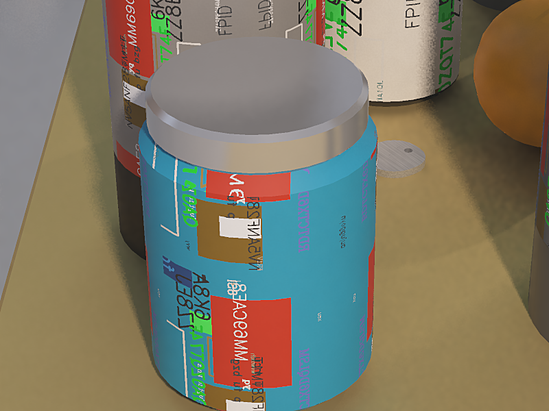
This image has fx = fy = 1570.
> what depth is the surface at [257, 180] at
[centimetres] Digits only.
50.7
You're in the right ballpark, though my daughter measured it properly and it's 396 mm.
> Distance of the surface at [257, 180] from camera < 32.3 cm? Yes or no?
No
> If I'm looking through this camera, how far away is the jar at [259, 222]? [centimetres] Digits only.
39.9
